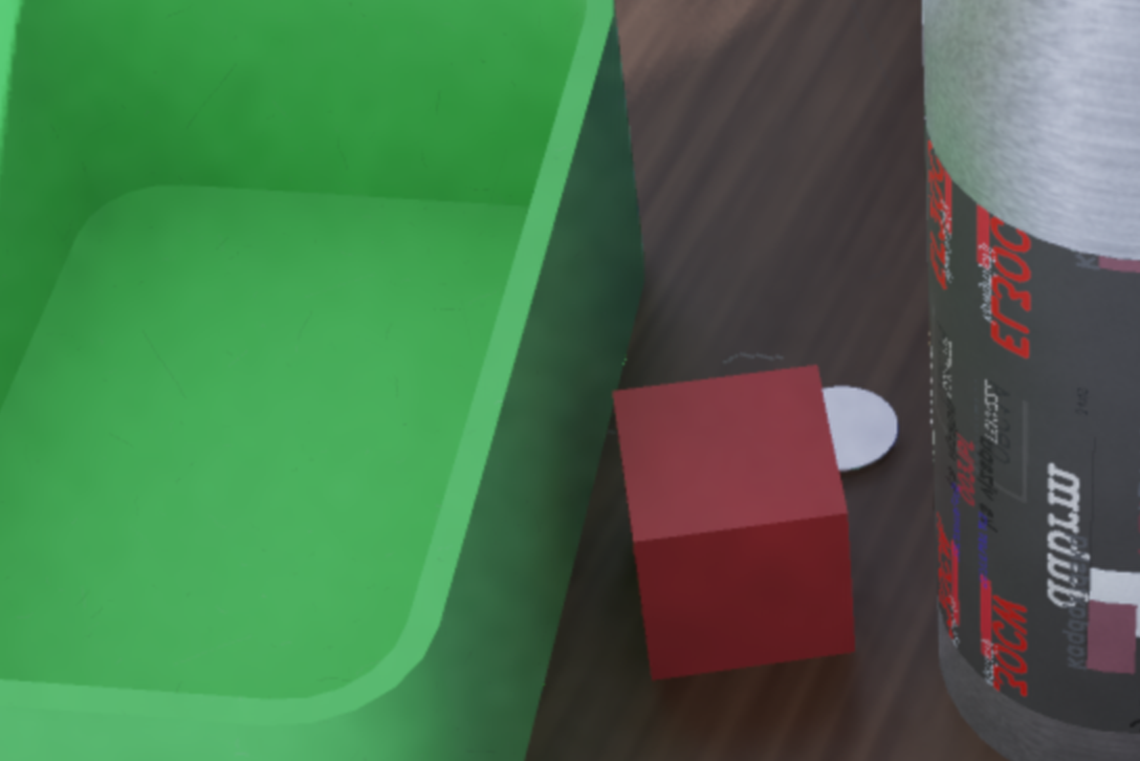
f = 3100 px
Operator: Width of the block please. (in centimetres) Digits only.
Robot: 3.2
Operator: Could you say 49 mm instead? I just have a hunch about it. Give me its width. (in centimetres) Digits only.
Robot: 3.2
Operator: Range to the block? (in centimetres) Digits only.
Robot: 46
